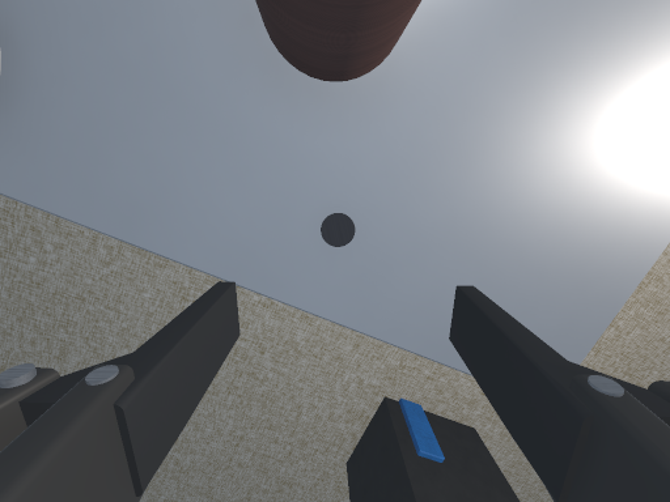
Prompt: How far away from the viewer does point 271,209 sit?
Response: Approximately 199 mm.

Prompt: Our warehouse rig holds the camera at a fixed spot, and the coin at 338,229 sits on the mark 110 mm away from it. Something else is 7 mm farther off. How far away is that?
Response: That comes to 117 mm.

